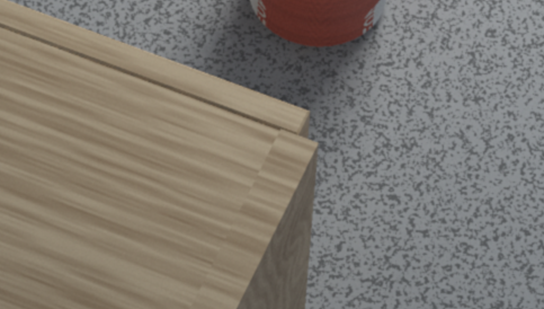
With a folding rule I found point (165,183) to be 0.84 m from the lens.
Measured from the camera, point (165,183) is 0.84 m away.
